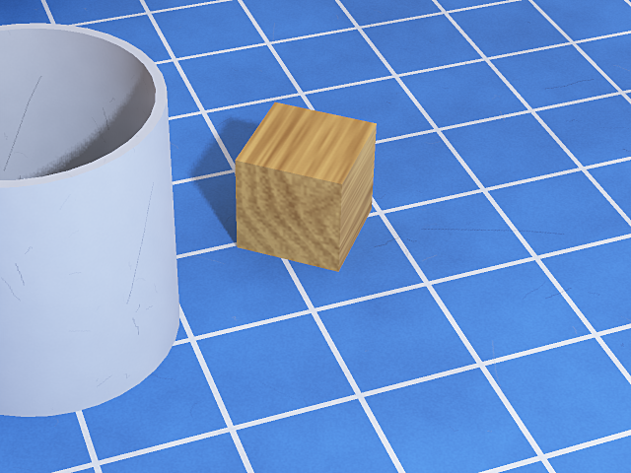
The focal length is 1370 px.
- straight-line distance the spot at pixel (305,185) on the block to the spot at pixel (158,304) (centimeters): 6.3
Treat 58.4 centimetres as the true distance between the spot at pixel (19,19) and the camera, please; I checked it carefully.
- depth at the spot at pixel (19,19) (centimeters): 58.4
